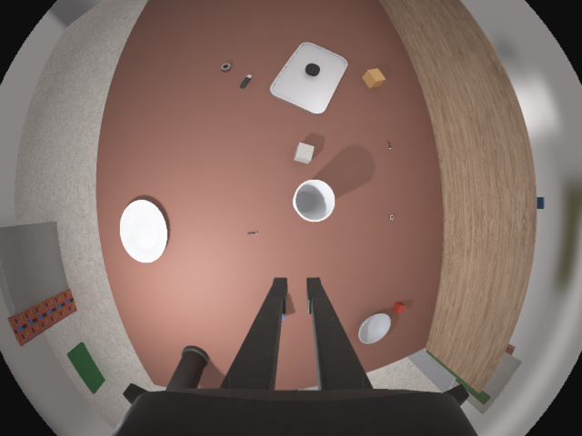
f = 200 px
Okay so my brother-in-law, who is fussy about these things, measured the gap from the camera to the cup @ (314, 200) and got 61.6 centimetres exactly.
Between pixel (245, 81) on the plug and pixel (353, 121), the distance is 40.1 centimetres.
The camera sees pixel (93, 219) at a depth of 149.3 centimetres.
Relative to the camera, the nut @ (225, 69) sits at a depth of 54 centimetres.
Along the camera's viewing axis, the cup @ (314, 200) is 61.6 centimetres out.
